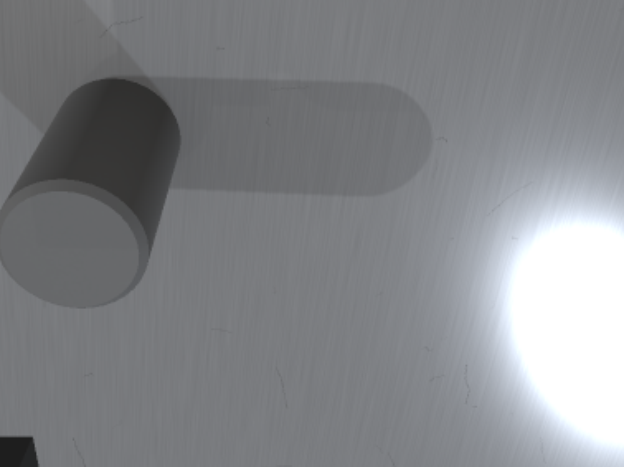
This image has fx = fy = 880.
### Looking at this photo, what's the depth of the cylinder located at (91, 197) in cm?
14.4

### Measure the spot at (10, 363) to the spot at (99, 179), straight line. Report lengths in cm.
9.6

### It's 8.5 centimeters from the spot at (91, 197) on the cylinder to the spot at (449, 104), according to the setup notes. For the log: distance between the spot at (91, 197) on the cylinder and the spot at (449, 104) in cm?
8.5

